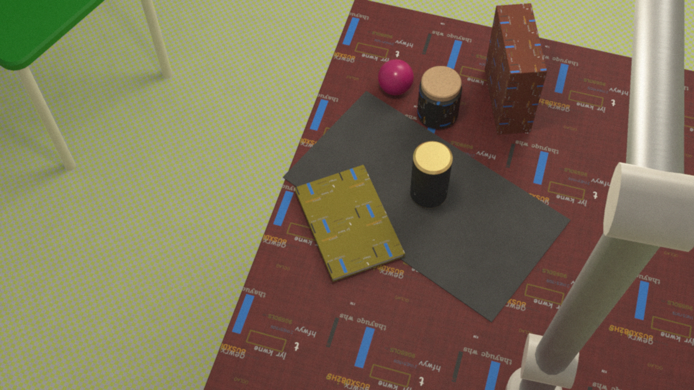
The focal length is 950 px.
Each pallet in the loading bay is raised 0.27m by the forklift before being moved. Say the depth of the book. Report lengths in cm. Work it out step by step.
Real size ≈ 13.3 cm
Edges: (314, 236), (383, 207)
Apparent size = √((383 − 314)² + (236 − 207)²) = 75 px
Depth = focal length × real size / apparent size = 950 × 13.3 / 75 = 168.5 cm
